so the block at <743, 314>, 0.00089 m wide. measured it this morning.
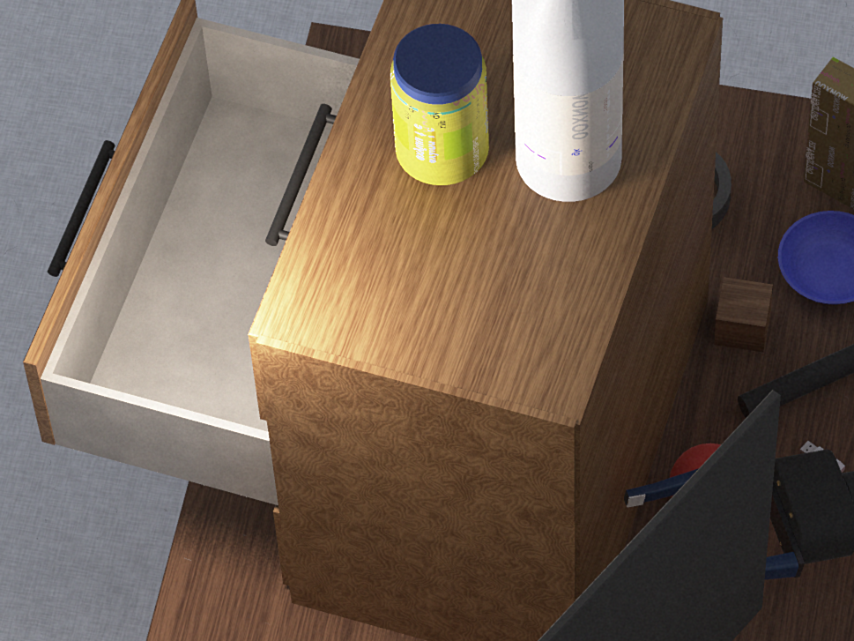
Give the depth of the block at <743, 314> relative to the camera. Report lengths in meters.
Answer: 3.73 m.
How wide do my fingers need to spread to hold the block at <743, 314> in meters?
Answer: That 0.00089 m doesn't fit this picture. I'd estimate 0.05 m.
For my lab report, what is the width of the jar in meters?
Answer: 0.08 m.
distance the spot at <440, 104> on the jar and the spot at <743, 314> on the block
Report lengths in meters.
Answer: 0.61 m.
